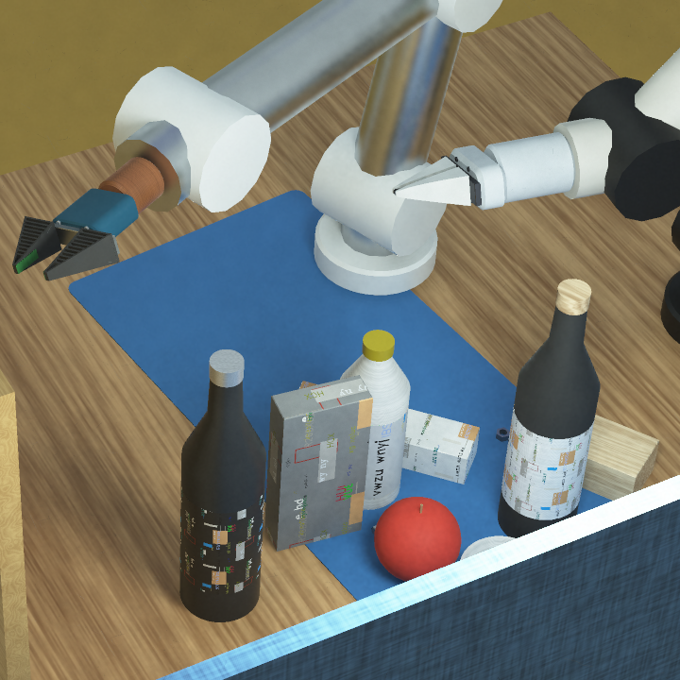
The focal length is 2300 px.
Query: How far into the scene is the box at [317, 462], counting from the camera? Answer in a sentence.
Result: Its depth is about 2.15 metres.
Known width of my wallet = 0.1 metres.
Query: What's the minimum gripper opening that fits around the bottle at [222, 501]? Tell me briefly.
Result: 0.07 metres, roughly.
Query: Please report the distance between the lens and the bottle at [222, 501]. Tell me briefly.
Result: Around 2.04 metres.
